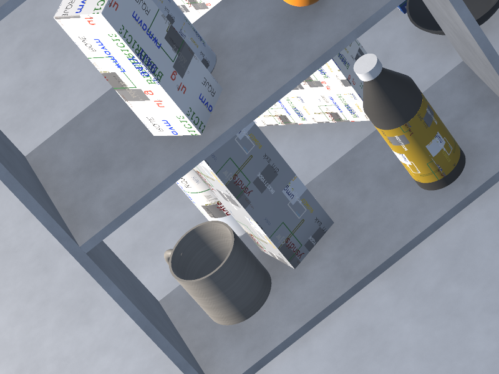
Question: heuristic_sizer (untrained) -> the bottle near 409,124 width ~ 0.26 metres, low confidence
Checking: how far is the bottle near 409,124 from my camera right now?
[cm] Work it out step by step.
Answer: Real span ≈ 6.6 cm
Edge pixels: (382, 137), (428, 103)
Apparent span = √((428 - 382)² + (137 - 103)²) = 57 px
Focal length ≈ 2120 px
Depth = focal length × real span / apparent span = 2120 × 6.6 / 57 = 245.5 cm
